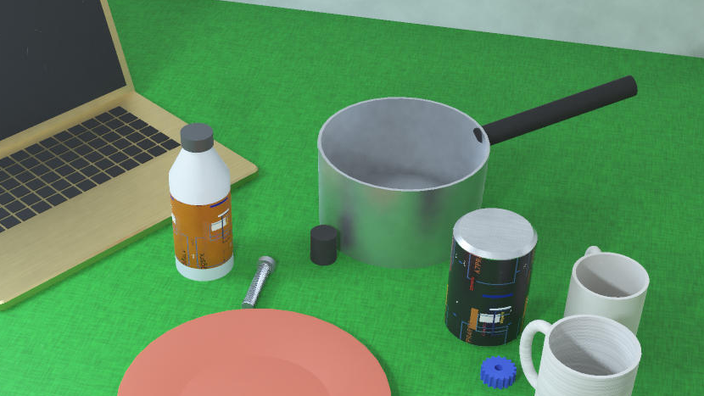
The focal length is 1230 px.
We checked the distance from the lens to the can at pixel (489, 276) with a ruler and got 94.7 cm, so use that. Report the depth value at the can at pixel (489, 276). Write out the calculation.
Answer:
Distance from the camera = 94.7 cm (your figure)
No estimate is needed, so the answer is 94.7 cm.
